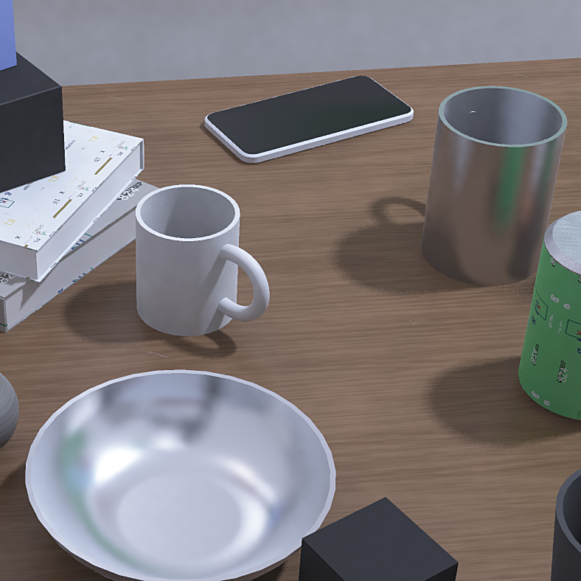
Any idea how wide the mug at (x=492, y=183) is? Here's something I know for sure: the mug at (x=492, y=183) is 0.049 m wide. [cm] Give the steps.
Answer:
Physical size ≈ 4.9 cm, as given
No estimate is needed, so the answer is 4.9 cm.
